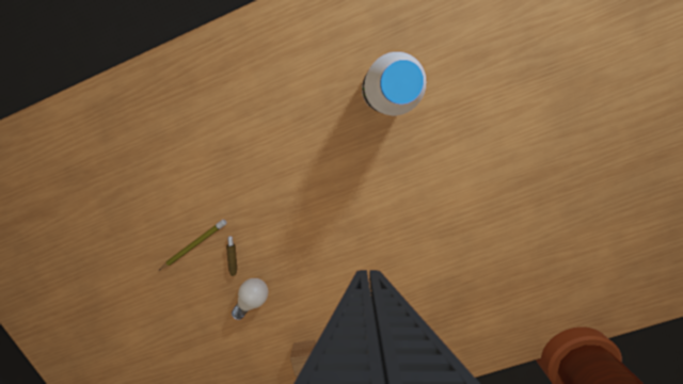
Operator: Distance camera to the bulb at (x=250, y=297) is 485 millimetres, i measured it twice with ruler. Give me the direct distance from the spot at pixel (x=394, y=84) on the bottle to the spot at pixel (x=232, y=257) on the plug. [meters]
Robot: 0.355 m
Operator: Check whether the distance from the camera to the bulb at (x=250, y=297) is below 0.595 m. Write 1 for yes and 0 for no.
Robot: 1
